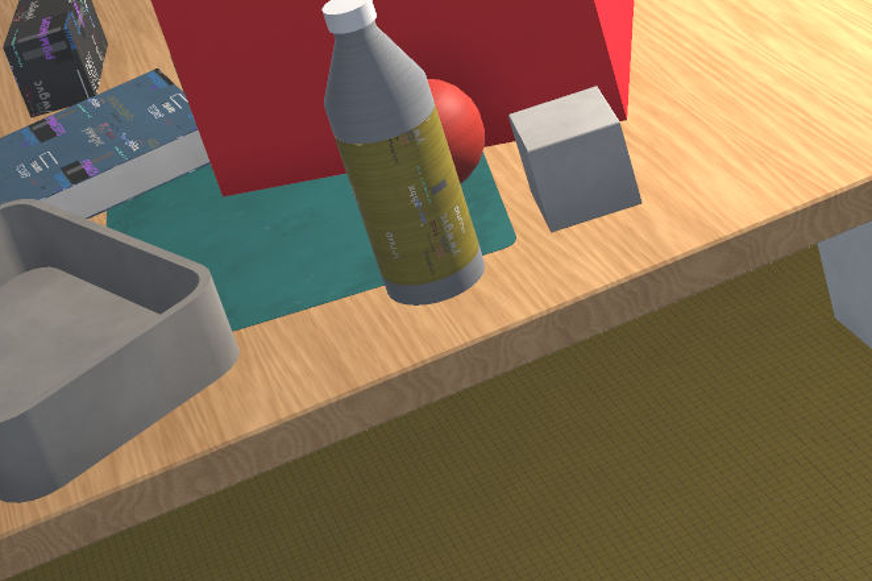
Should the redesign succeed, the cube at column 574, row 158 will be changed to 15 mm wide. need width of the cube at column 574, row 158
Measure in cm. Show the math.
Distance ~ 123.8 cm
Edge pixels: (525, 174), (624, 143)
Size in the image = sqrt((624 - 525)**2 + (174 - 143)**2) = 104 px
Focal length ~ 1970 px
Real size = distance * size in the image / focal length = 123.8 * 104 / 1970 = 6.5 cm
